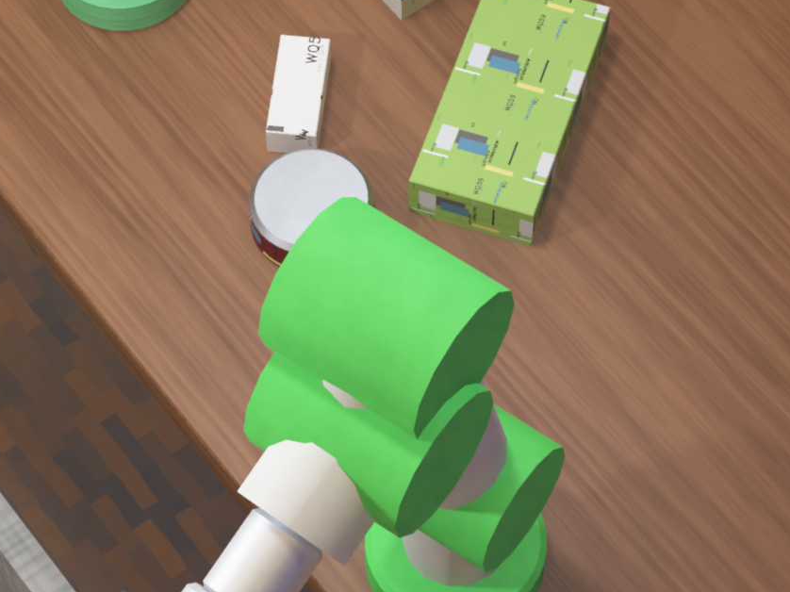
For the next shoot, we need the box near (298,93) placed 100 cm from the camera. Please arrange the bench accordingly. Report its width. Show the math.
Depth ≈ 192.7 cm
Endpoints: (272, 91), (325, 98)
Apparent size = √((325 - 272)² + (98 - 91)²) = 53 px
Focal length ≈ 2770 px
Physical size = depth · apparent size / focal length = 192.7 · 53 / 2770 = 3.7 cm
